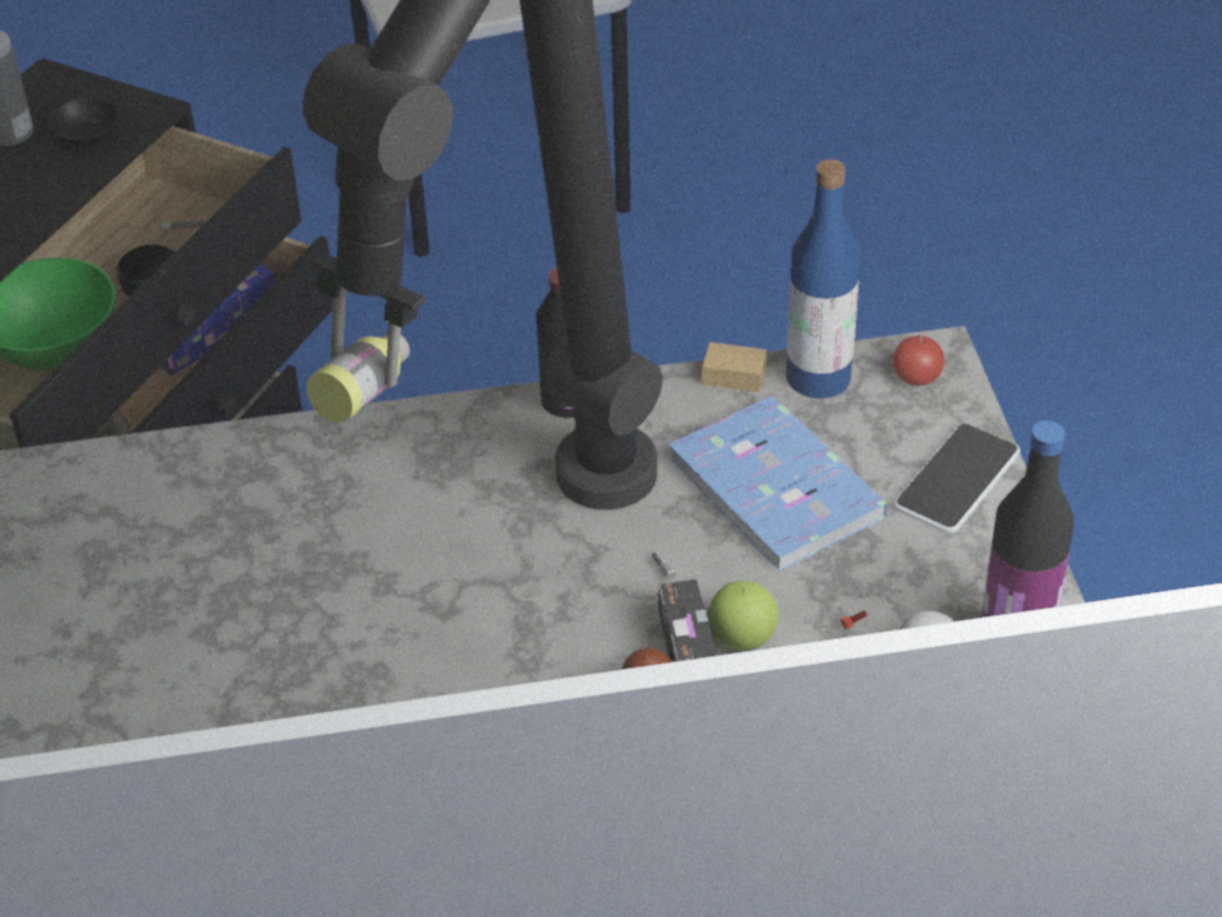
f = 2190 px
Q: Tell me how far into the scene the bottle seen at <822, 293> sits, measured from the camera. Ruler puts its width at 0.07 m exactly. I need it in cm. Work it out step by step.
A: True size: about 7.0 cm (your figure)
Endpoints: (791, 276), (857, 281)
Size in pixels = sqrt((857 - 791)^2 + (281 - 276)^2) = 66 px
Distance = focal length * true size / size in pixels = 2190 * 7.0 / 66 = 232.3 cm
